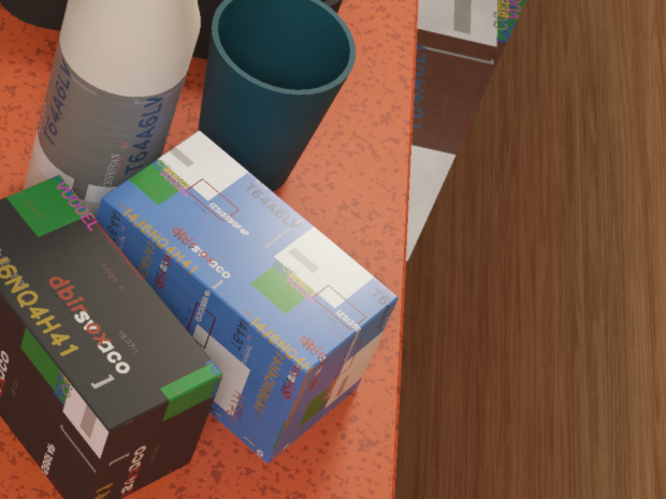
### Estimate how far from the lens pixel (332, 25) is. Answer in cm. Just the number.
112.2

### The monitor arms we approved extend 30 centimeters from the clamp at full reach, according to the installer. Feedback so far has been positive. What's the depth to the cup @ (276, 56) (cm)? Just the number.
114.9

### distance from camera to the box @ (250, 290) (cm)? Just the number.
101.7

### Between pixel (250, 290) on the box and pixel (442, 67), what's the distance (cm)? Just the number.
116.3

